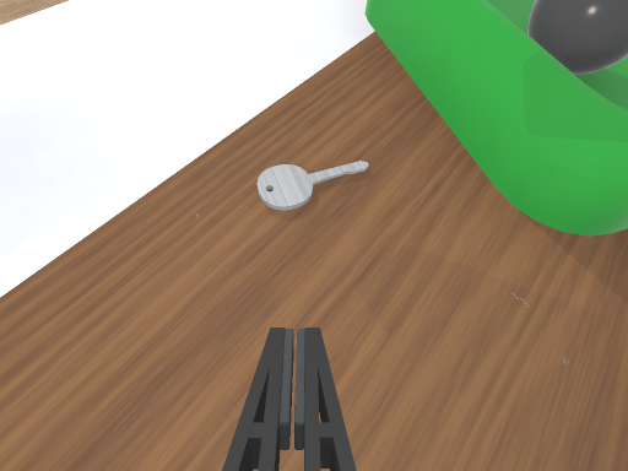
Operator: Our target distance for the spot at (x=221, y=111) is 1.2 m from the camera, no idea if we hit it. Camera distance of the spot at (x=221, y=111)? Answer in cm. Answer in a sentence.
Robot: The z-distance from the camera to the spot at (x=221, y=111) is 20.4 centimeters.
